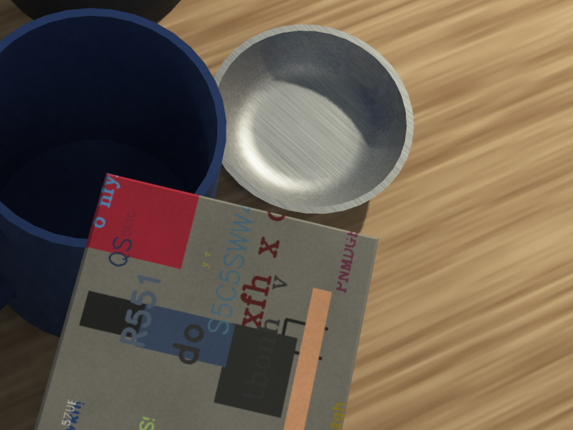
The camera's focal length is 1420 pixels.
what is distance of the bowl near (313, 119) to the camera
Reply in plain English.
The bowl near (313, 119) has a depth from the camera of 0.595 m.
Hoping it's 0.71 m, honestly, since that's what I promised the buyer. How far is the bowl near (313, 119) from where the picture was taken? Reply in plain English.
The distance between the lens and the bowl near (313, 119) is 0.595 m.
